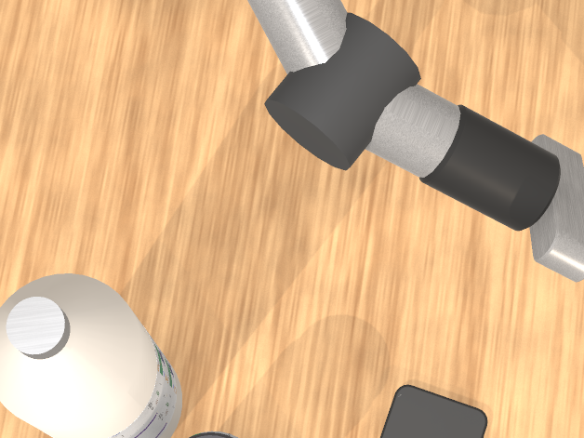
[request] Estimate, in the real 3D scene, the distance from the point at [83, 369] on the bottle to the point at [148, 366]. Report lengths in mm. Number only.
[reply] 79
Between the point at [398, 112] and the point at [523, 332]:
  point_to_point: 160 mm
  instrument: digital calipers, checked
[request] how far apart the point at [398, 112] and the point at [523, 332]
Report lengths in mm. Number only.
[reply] 160
